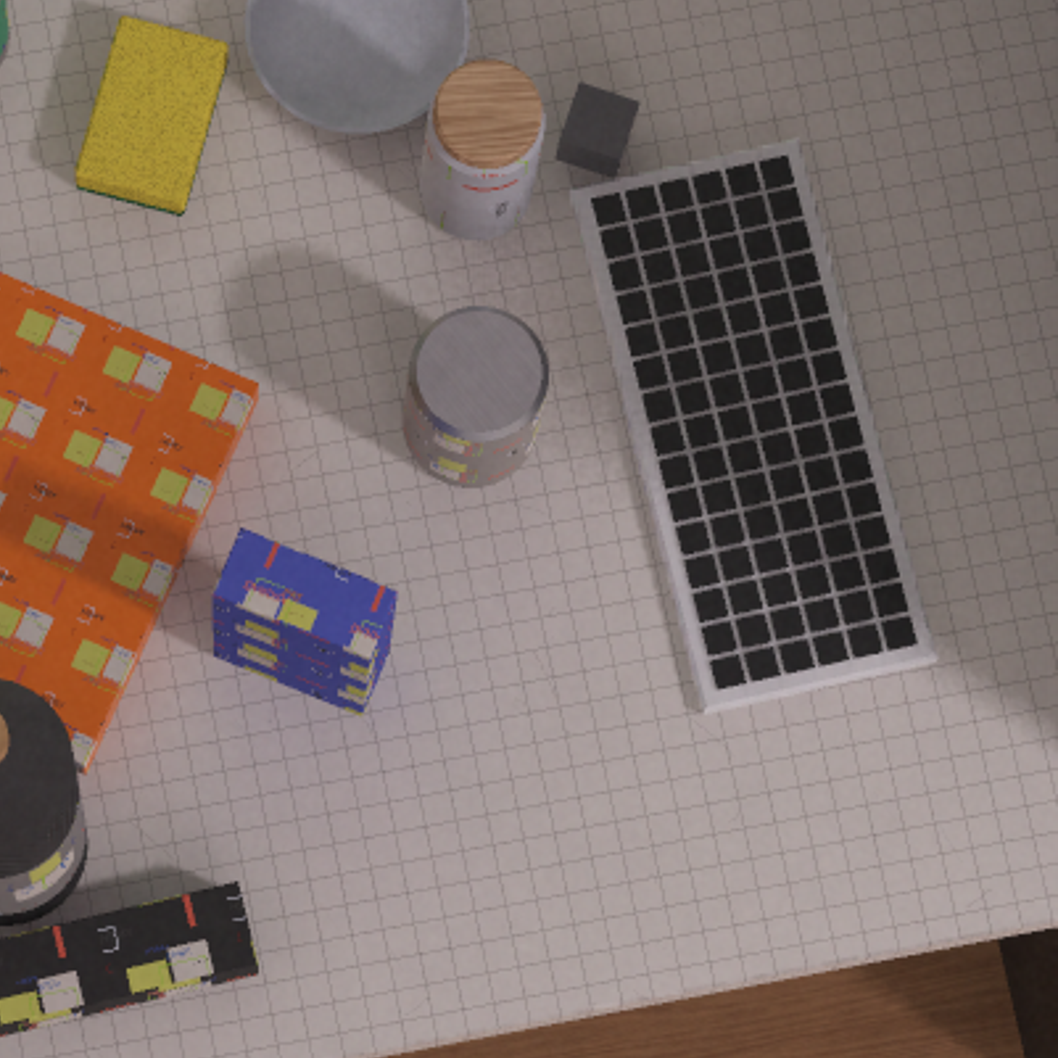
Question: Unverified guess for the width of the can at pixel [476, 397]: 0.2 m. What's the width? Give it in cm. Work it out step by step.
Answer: Depth ≈ 258.9 cm
Edges: (406, 387), (542, 406)
Size in pixels = √((542 − 406)² + (406 − 387)²) = 137 px
Focal length ≈ 4940 px
Physical size = depth × size in pixels / focal length = 258.9 × 137 / 4940 = 7.2 cm
